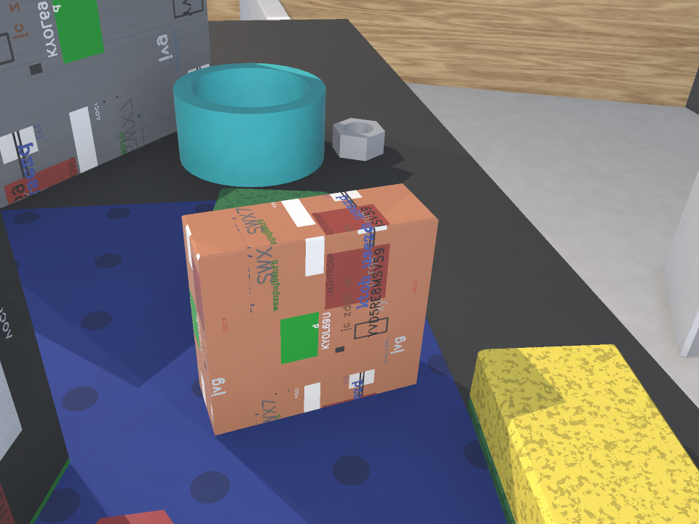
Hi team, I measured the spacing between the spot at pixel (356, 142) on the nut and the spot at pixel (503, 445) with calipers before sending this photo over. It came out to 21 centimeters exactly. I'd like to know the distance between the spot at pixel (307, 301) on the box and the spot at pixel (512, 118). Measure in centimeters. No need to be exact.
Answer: approximately 197 centimeters
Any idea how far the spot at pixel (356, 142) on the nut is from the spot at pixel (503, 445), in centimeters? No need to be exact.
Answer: 21 centimeters
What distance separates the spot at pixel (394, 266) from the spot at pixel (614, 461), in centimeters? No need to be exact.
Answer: approximately 7 centimeters
